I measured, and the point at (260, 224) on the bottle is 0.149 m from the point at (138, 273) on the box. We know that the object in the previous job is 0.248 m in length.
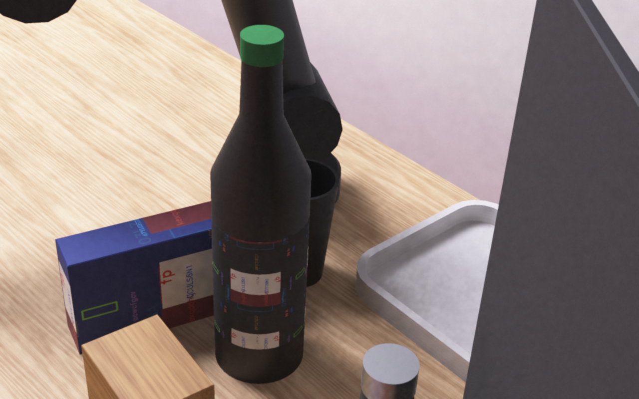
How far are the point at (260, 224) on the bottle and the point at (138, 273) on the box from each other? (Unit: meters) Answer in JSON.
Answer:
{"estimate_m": 0.149}
